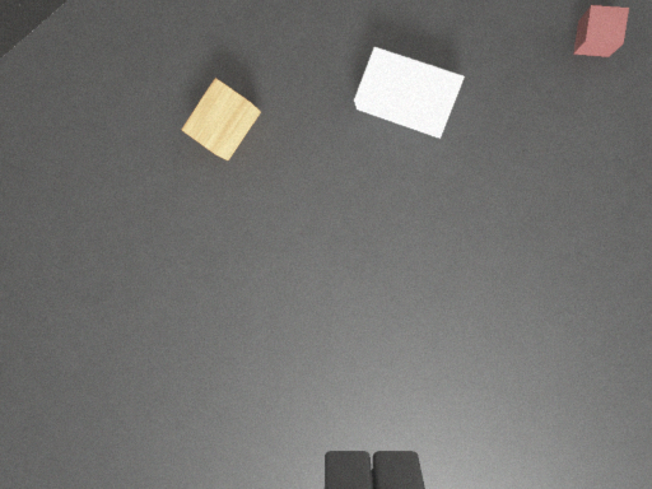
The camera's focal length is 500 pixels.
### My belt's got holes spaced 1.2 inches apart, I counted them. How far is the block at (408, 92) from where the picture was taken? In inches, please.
I'd say 13.6 inches.

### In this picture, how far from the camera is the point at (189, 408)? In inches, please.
Roughly 15.7 inches from the viewpoint.

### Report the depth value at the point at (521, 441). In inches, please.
Maybe 14.2 inches.

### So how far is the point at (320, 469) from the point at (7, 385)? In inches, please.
About 10.8 inches.

